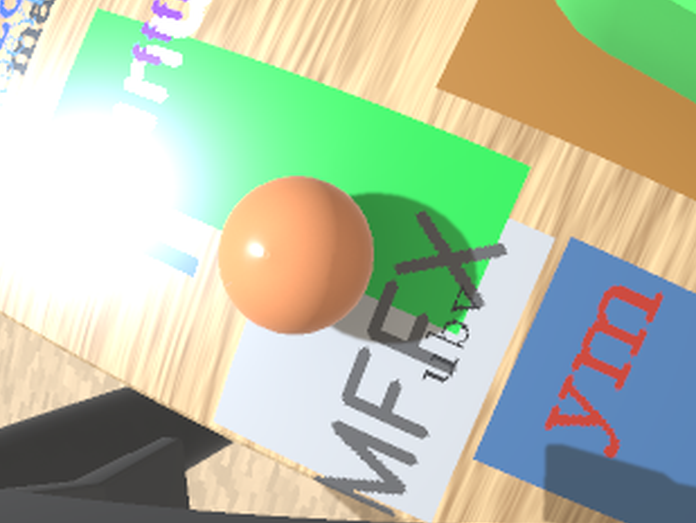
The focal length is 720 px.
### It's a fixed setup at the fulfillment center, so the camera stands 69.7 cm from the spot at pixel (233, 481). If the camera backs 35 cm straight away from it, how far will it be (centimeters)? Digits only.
104.7

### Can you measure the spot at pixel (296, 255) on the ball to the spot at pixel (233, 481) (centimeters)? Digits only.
60.7

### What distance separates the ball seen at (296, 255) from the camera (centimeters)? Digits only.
13.9

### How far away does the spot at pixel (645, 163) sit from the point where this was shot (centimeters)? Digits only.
15.2

